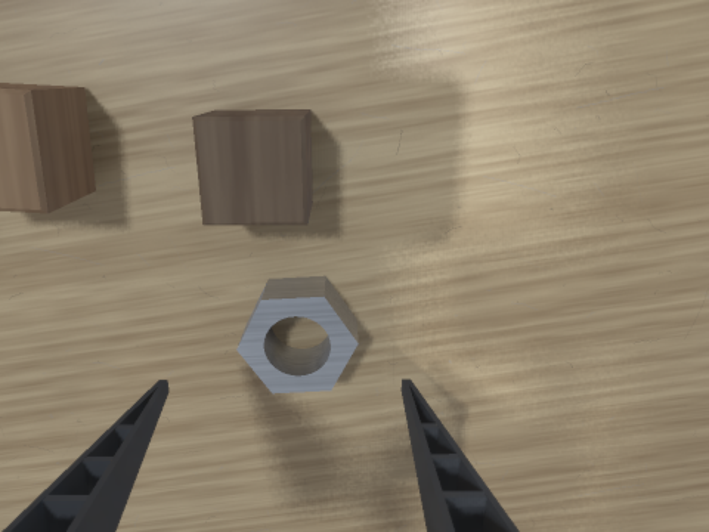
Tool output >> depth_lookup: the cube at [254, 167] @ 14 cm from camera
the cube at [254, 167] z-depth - 14 cm
